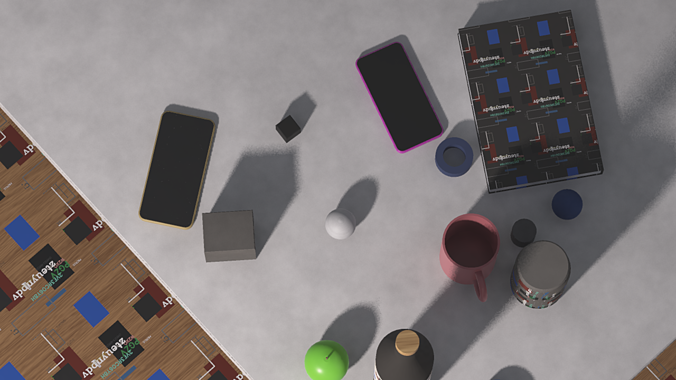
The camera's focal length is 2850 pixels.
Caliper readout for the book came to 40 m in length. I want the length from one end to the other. 40 m can't be right. It looks like about 0.24 m.
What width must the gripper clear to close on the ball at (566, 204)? About 0.04 m.
